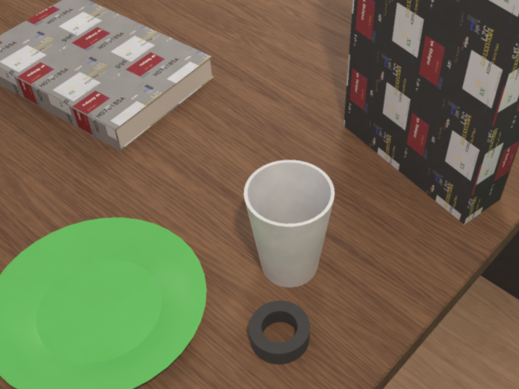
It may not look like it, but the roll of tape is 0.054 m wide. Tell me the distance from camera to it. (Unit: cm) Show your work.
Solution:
Actual size ≈ 5.4 cm (from the question)
Edges: (249, 332), (309, 332)
Size in pixels = 309 - 249 = 60 px
Focal length ≈ 670 px
Distance = focal length * actual size / size in pixels = 670 * 5.4 / 60 = 60.3 cm
